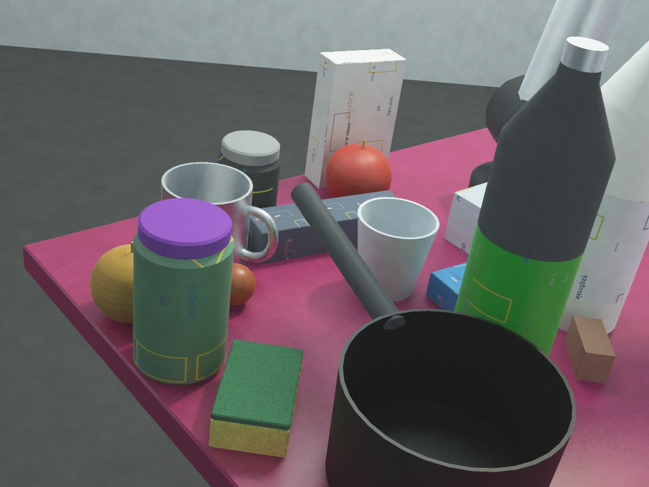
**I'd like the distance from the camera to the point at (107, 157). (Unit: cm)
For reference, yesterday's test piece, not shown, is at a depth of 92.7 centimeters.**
Around 237.2 centimeters.

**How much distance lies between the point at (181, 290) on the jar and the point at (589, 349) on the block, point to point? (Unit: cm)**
37.2 centimeters

